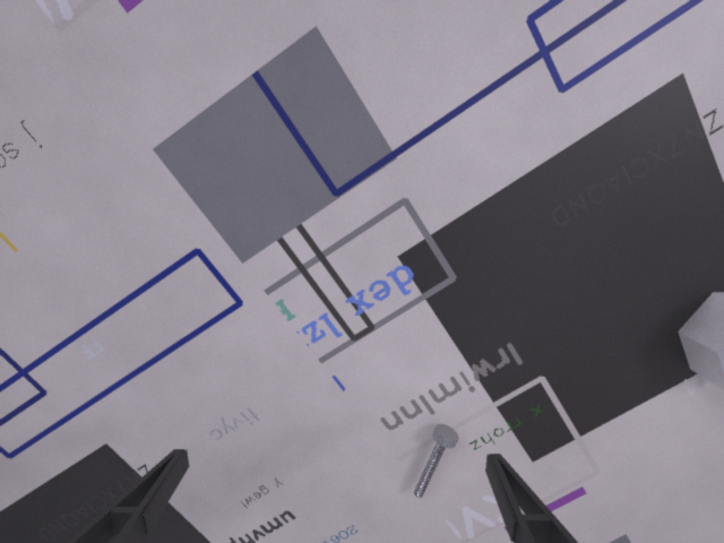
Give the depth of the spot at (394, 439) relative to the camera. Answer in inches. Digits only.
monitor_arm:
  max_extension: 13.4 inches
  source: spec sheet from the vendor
6.3

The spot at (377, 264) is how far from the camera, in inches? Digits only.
5.5

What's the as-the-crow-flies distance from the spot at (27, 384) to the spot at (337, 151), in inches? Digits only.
5.6

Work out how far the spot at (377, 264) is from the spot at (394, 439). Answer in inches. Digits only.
2.9

